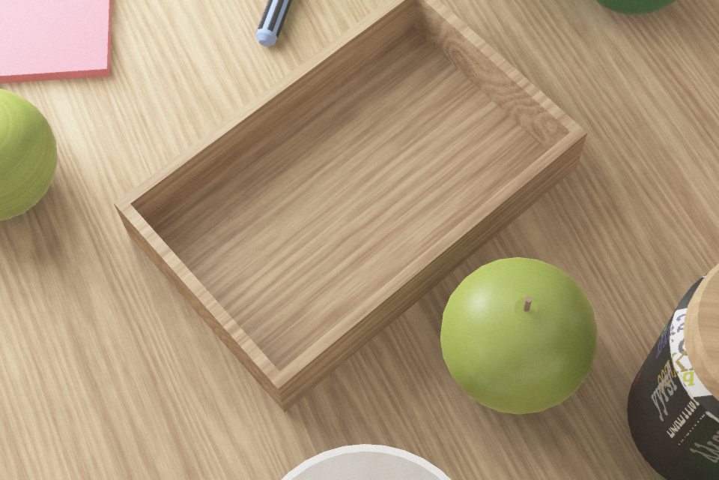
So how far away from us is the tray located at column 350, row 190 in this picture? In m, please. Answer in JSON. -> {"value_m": 0.554}
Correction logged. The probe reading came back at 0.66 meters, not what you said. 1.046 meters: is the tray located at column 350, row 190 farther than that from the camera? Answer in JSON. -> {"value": false}
